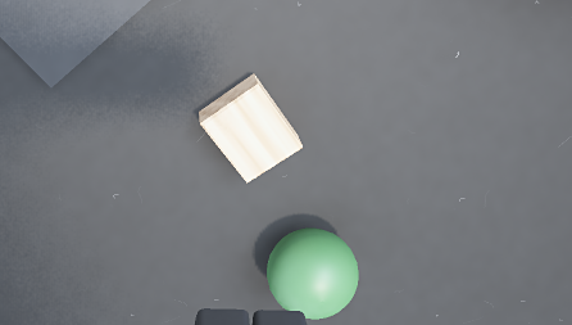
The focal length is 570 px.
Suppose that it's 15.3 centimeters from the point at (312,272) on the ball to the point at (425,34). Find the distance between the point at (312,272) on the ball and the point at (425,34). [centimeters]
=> Based on your figure, 15.3 centimeters.
